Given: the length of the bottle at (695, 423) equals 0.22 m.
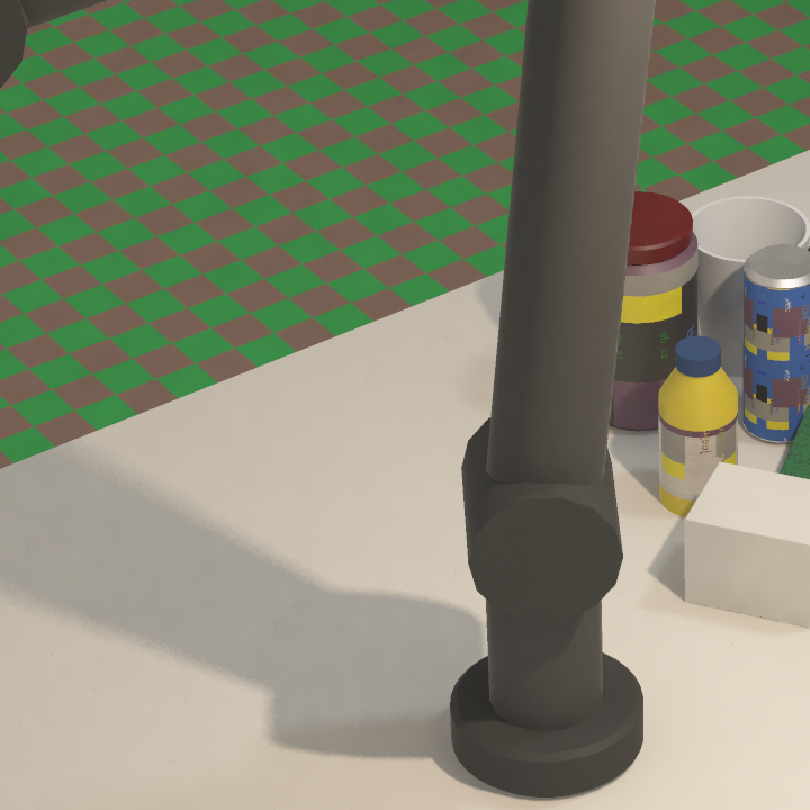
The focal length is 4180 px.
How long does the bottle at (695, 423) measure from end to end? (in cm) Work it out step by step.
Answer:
Real span ≈ 22.0 cm (from the question)
Answer: 22.0 cm
